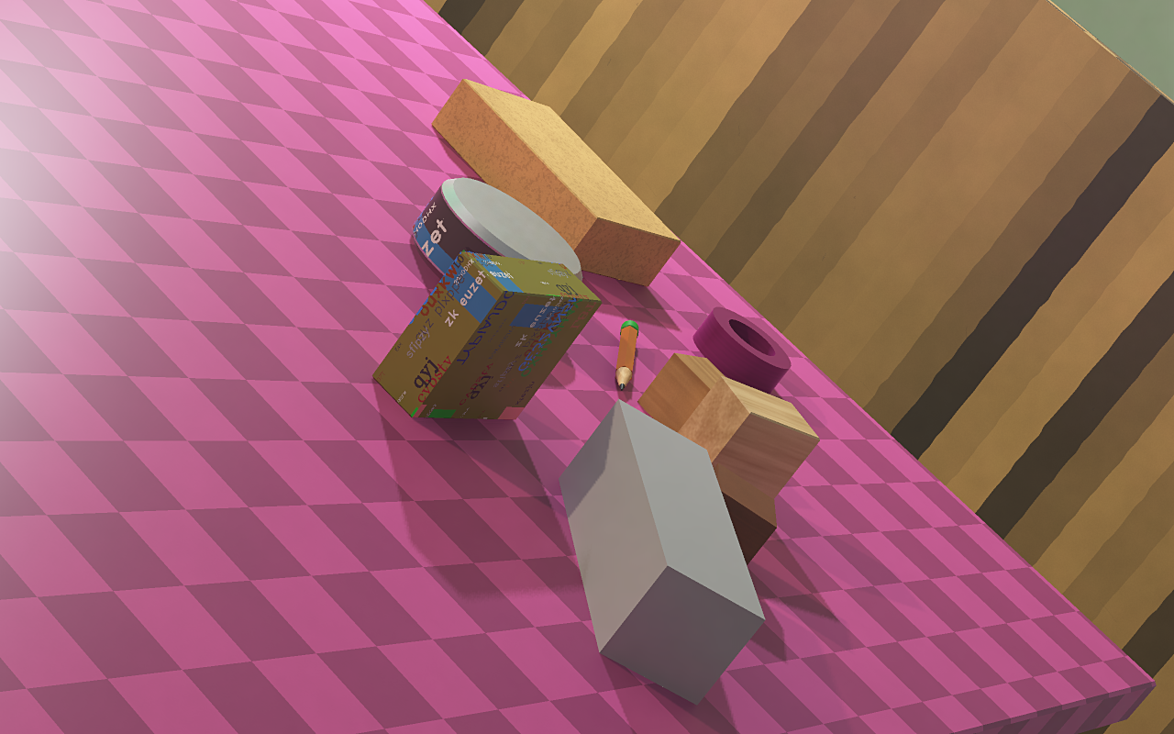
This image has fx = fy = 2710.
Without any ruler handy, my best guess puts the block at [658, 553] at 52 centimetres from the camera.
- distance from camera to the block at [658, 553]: 107 centimetres.
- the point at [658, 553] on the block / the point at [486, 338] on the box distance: 14 centimetres.
